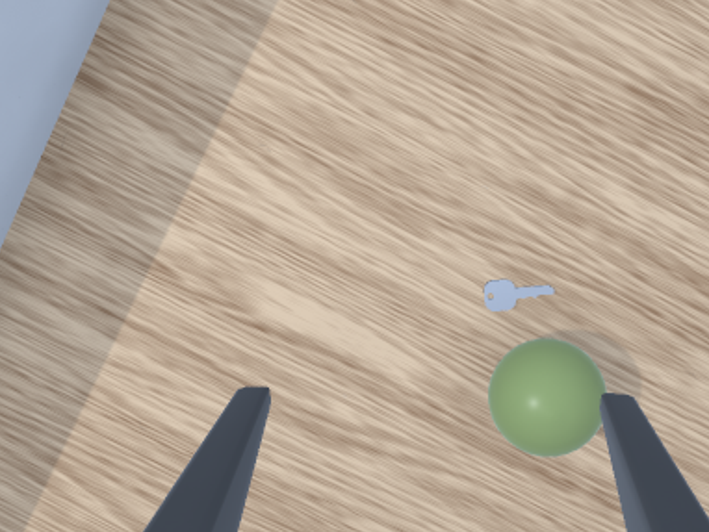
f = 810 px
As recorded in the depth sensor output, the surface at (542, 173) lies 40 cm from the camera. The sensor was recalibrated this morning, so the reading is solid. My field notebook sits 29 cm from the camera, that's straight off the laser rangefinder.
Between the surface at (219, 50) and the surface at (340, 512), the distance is 25 cm.
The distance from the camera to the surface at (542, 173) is 40 cm.
